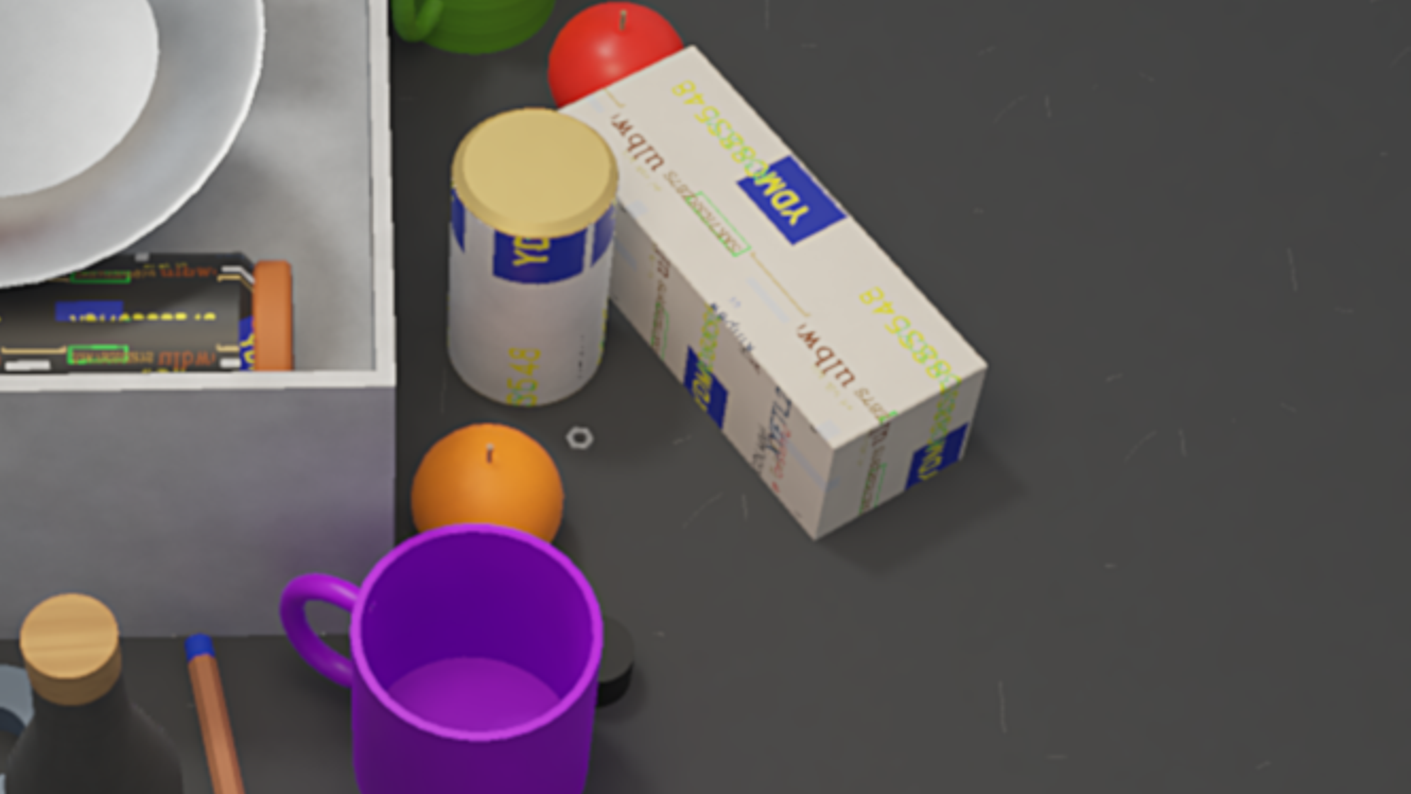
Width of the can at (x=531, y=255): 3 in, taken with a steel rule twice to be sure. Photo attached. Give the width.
3 in
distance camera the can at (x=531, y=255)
~55.3 in
